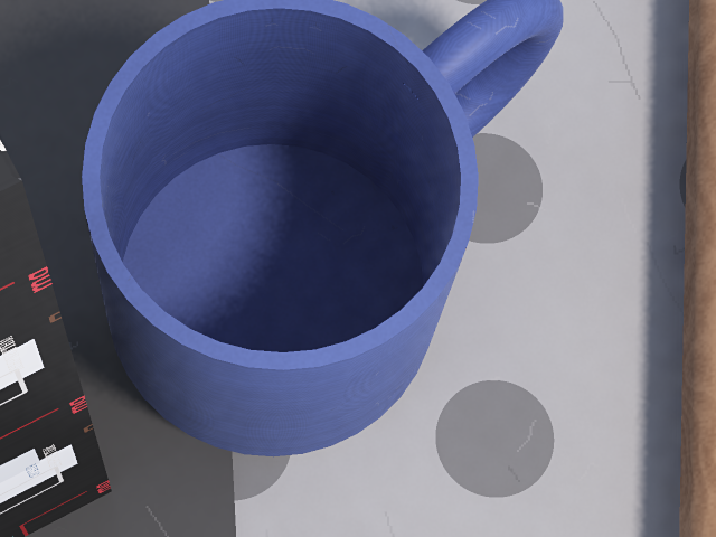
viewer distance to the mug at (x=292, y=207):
0.455 m
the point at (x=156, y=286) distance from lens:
0.449 m
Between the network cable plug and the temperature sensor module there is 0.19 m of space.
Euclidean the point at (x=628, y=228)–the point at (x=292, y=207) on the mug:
0.071 m
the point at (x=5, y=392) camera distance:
0.327 m
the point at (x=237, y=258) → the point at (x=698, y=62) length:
0.103 m
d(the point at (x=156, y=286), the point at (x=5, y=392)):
0.124 m
